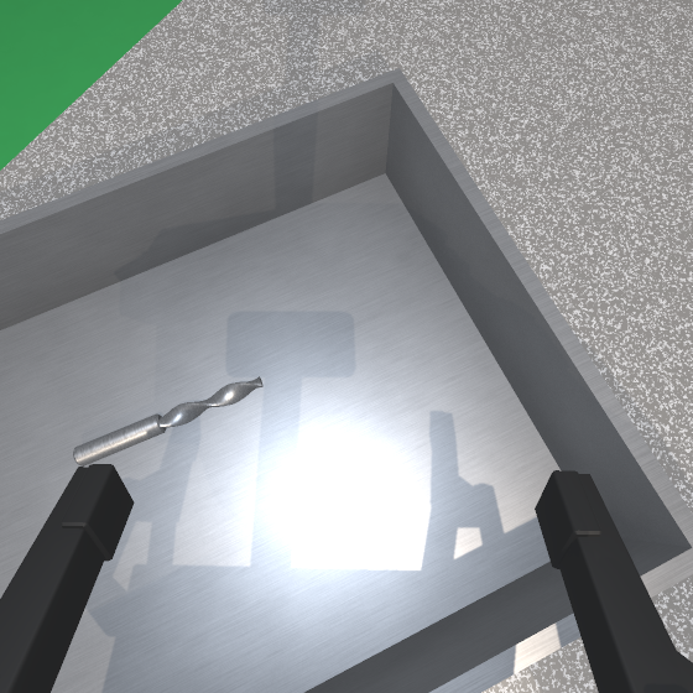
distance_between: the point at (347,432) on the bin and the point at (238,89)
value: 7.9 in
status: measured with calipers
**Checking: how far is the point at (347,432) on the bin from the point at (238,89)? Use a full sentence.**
The direct distance between the point at (347,432) on the bin and the point at (238,89) works out to 7.9 in.

